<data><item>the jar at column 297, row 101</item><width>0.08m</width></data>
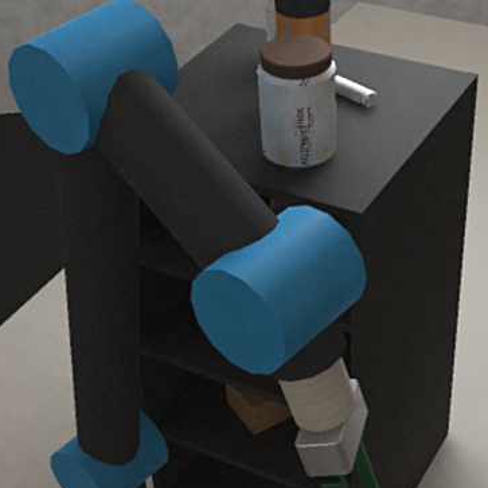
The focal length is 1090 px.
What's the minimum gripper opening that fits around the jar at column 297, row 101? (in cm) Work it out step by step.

True size = 8.0 cm, as given
No estimate is needed, so the answer is 8.0 cm.
